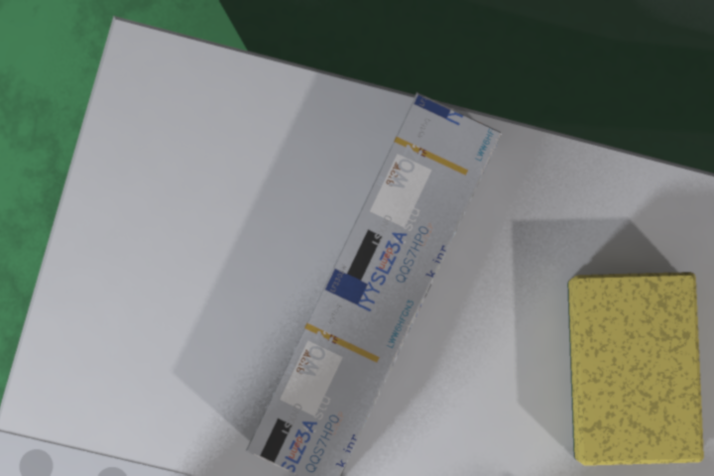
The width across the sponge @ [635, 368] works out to 6.2 cm.
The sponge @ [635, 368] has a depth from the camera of 67.9 cm.
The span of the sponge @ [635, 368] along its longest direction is 9.2 cm.
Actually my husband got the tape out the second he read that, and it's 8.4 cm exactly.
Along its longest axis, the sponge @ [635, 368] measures 8.4 cm.
